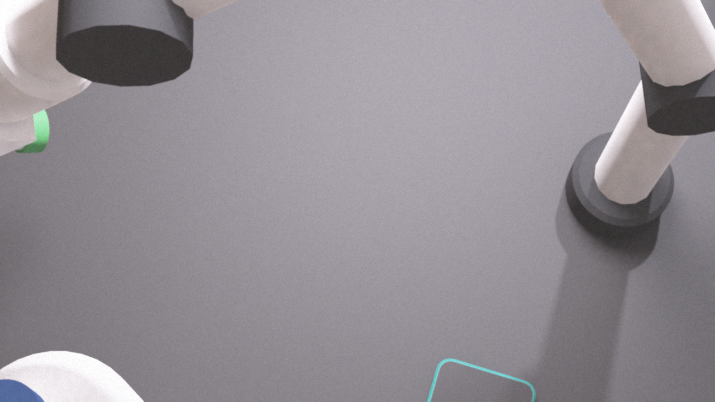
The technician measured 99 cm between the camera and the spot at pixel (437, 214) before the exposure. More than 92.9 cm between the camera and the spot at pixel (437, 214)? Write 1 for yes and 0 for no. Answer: 1
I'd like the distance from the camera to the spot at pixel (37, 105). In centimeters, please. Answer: 63.2 cm
